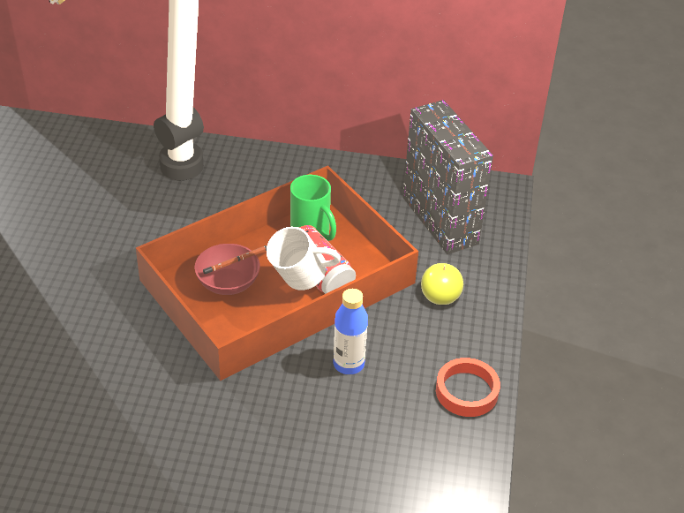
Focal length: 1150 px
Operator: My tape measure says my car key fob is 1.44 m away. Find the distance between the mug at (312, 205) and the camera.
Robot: The mug at (312, 205) sits about 1.92 m away.
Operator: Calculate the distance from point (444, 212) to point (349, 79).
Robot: Roughly 0.47 m.
